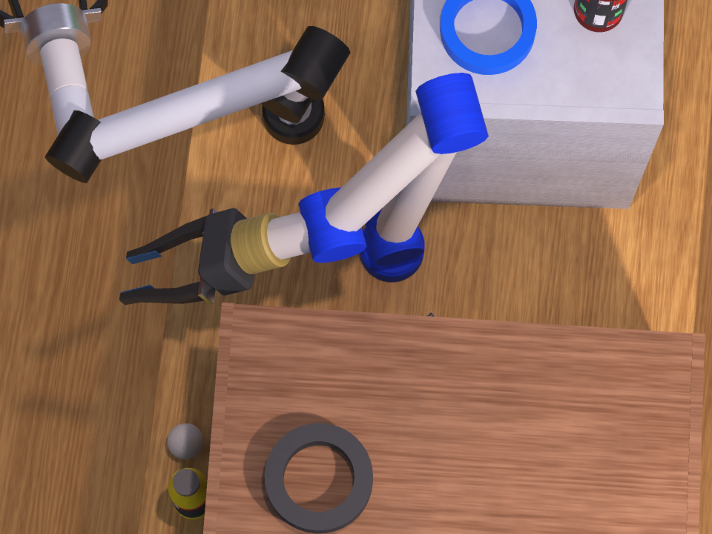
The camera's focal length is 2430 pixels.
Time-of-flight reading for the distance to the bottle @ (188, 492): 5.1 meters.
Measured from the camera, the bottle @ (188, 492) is 5.1 meters away.
